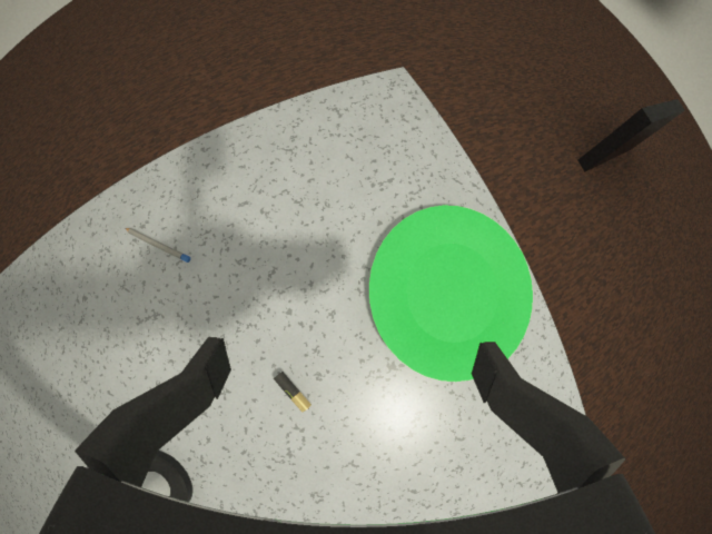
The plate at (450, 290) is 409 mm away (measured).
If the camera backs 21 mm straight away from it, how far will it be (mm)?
430 mm
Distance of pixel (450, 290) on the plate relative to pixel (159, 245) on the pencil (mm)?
~412 mm
